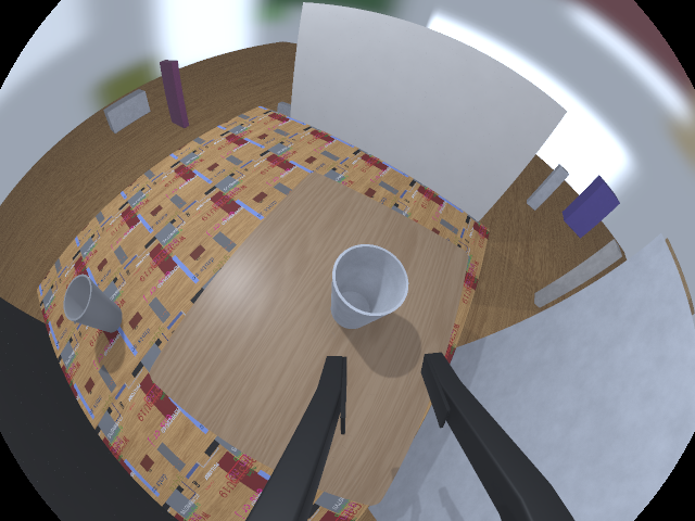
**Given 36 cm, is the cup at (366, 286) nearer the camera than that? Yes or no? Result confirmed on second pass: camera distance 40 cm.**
no

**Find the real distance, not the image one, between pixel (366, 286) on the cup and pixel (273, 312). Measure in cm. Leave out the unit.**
16.2

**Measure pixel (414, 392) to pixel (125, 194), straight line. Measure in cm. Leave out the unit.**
80.8

